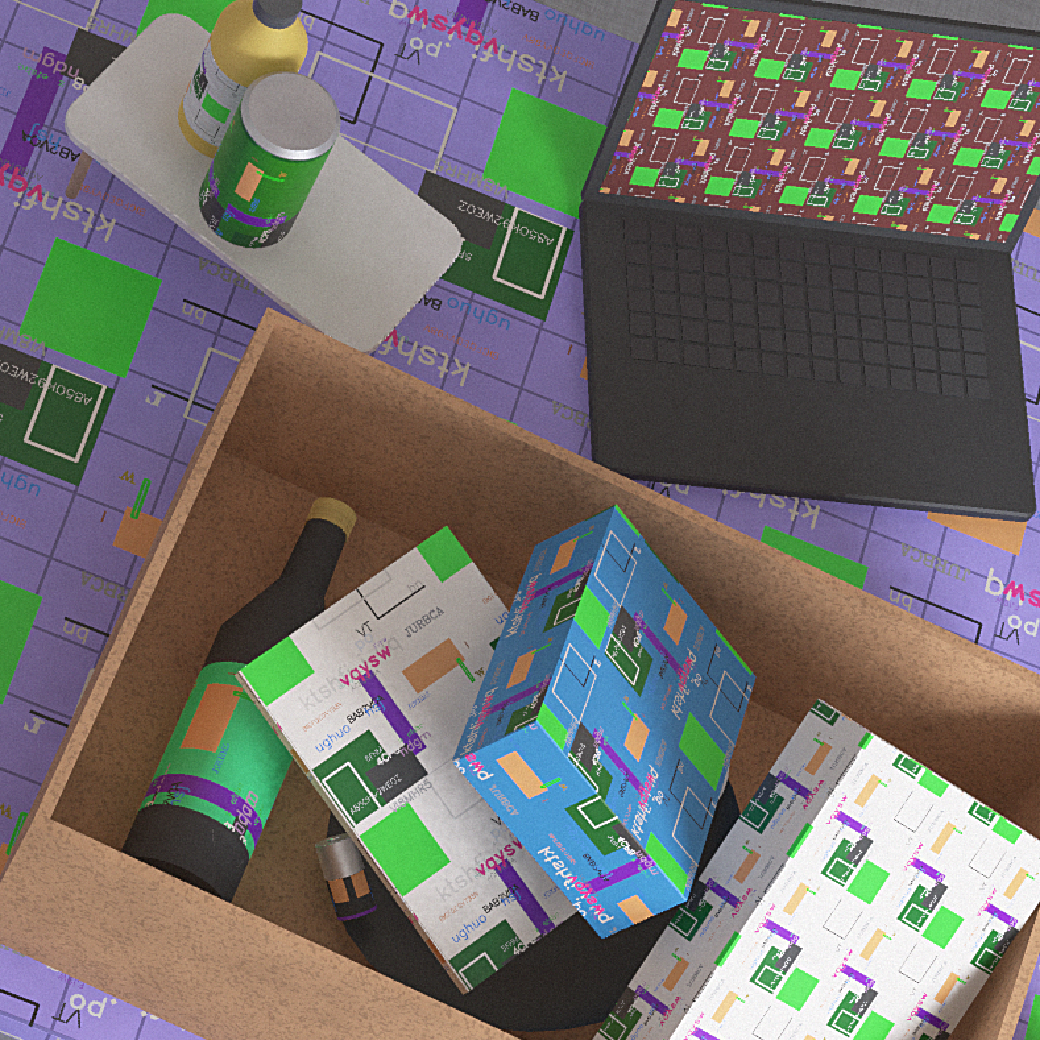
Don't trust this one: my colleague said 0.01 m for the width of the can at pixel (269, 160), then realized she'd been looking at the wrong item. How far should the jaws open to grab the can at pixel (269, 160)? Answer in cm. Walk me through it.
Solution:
Distance from the camera ~ 296.8 cm
Endpoints: (223, 137), (314, 182)
Size in pixels = sqrt((314 - 223)**2 + (182 - 137)**2) = 102 px
Focal length ~ 4620 px
Physical size = distance from the camera * size in pixels / focal length = 296.8 * 102 / 4620 = 6.6 cm
